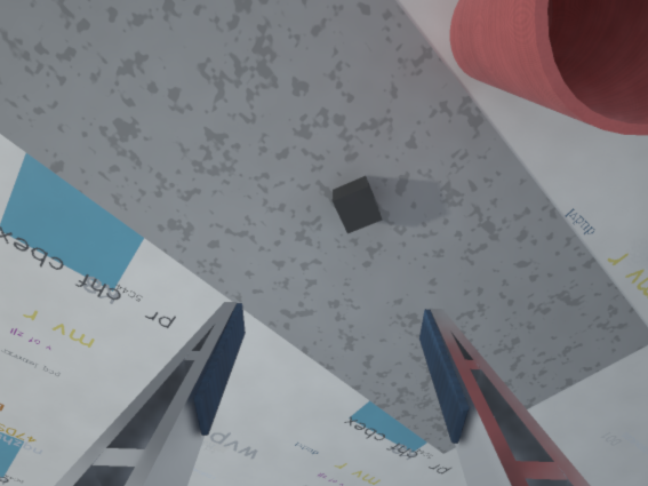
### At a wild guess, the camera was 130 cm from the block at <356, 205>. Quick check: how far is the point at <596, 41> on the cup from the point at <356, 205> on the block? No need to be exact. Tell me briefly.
roughly 13 cm

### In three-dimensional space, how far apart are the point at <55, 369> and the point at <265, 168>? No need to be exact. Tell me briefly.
Straight line: 26 cm.

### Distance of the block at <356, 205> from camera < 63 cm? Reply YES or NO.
YES.

